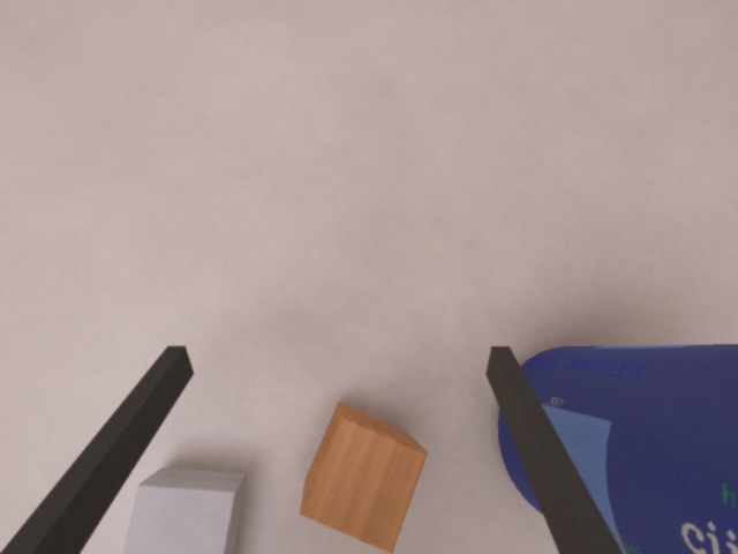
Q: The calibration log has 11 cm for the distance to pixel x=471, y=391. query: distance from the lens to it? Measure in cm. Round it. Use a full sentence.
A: Pixel x=471, y=391 is at a depth of 11 cm.
